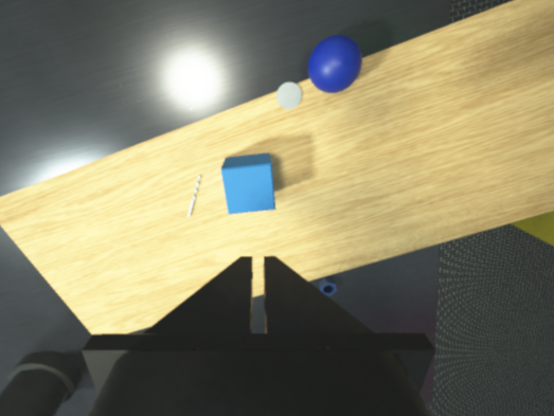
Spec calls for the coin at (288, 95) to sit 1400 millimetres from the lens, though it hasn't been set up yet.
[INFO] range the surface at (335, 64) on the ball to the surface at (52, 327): 463 millimetres
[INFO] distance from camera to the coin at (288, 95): 239 millimetres
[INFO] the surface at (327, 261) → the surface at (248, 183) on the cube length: 156 millimetres
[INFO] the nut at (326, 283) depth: 326 millimetres
